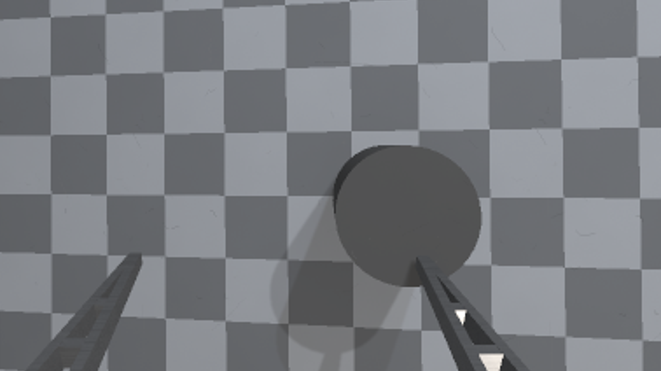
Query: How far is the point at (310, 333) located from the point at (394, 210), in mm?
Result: 88 millimeters
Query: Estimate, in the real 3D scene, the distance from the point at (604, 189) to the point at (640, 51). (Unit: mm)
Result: 60 millimeters
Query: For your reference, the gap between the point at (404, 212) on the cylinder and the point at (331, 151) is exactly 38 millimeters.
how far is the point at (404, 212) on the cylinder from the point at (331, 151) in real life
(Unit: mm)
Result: 38 millimeters
